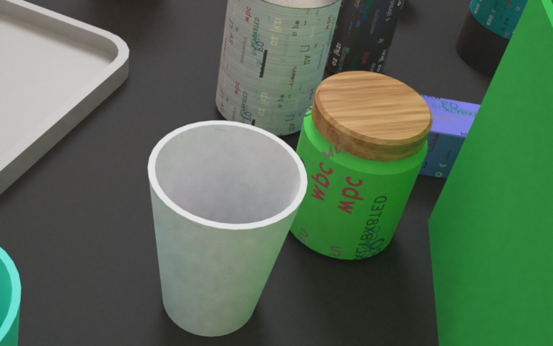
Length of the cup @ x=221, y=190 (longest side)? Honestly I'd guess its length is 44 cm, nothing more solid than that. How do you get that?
Depth ≈ 34.0 cm
Endpoints: (221, 120), (244, 323)
Apparent size = √((244 - 221)² + (323 - 120)²) = 204 px
Focal length ≈ 670 px
True size = depth × apparent size / focal length = 34.0 × 204 / 670 = 10.4 cm
